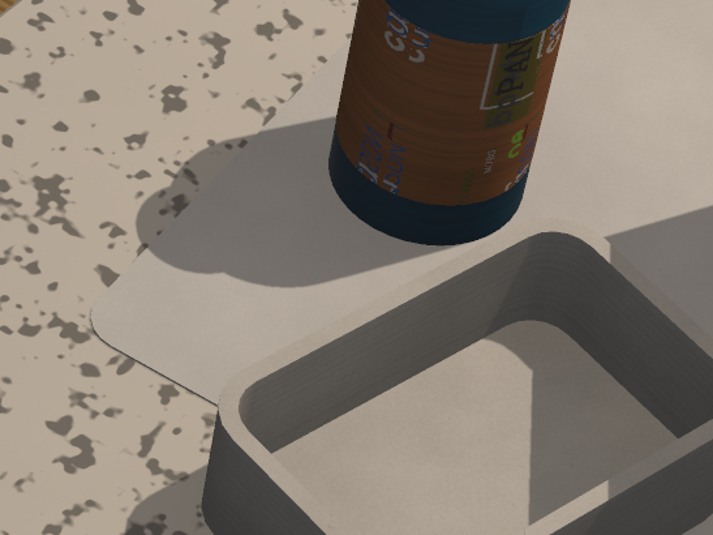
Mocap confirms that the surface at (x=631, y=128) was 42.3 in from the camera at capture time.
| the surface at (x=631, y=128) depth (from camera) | 42.3 in. |
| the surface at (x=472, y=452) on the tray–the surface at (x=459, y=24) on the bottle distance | 4.1 in. |
